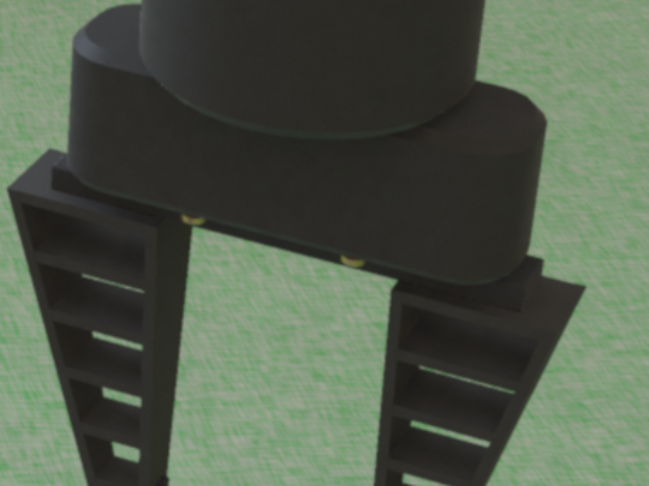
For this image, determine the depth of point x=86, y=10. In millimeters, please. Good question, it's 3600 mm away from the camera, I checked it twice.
3600 mm.
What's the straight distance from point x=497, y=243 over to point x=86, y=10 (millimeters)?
3008 mm.
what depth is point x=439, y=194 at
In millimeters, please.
622 mm.
